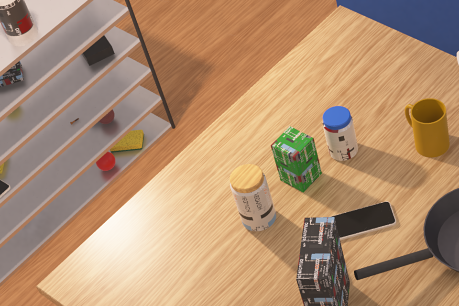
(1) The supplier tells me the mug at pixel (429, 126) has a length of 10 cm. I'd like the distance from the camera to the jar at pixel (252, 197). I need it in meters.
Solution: 1.91
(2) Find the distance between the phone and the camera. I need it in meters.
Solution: 1.96
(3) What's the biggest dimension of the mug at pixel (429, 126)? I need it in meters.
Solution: 0.1
